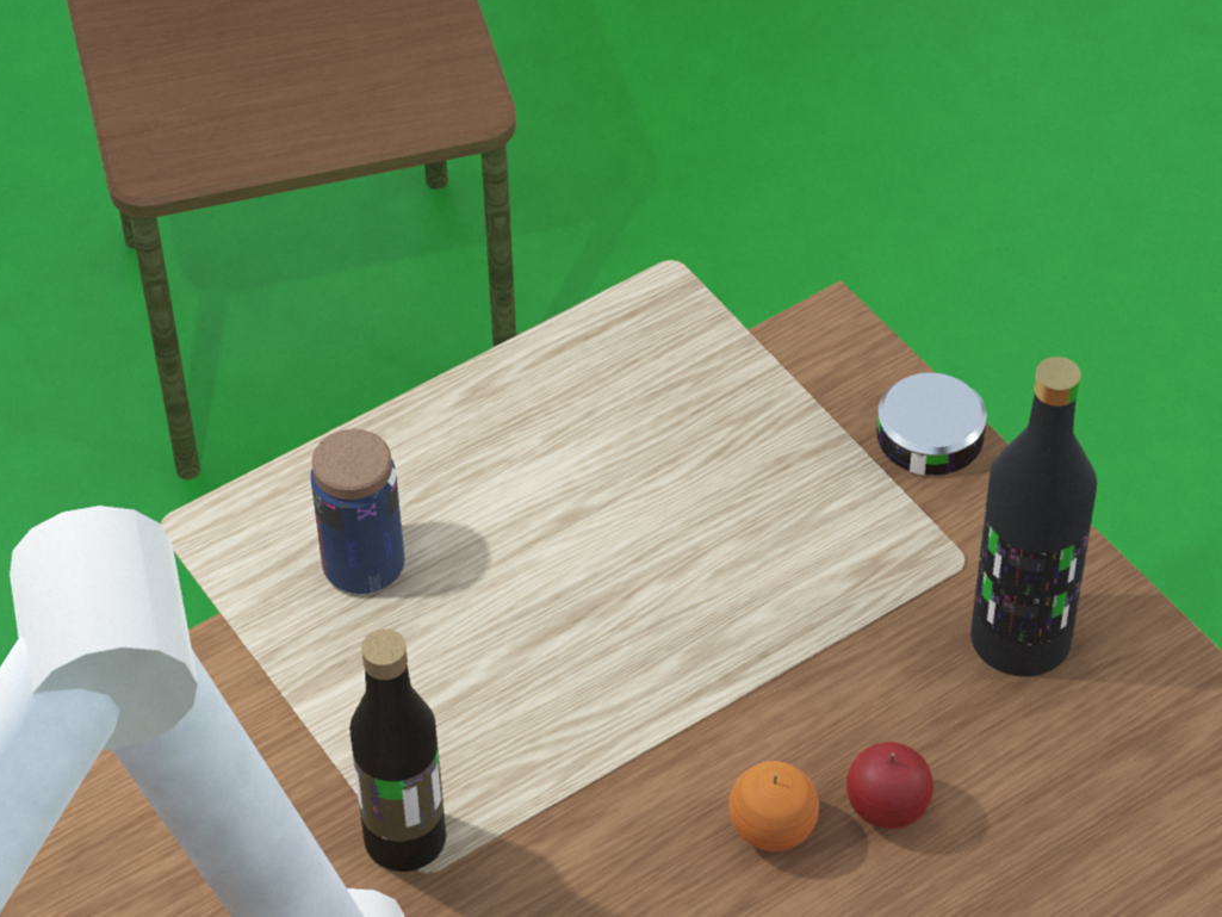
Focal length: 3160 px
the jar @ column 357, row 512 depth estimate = 2.35 meters.
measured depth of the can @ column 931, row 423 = 2.49 meters.
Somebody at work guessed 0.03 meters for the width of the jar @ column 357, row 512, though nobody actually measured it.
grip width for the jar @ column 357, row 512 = 0.06 meters.
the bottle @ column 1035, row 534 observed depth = 2.24 meters.
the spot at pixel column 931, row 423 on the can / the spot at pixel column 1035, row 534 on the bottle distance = 0.26 meters.
